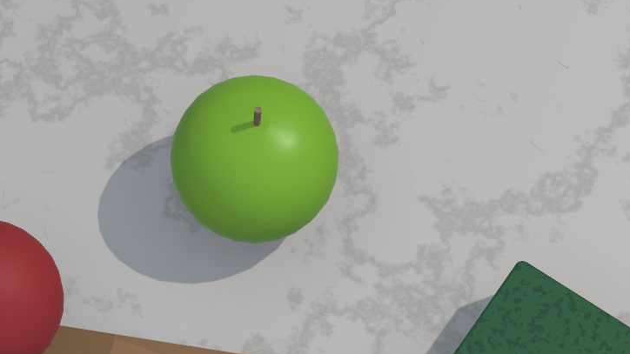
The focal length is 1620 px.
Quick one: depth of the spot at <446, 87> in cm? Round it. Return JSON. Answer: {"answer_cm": 65}
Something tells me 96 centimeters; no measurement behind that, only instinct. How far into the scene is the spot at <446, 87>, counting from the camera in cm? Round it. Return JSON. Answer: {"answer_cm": 65}
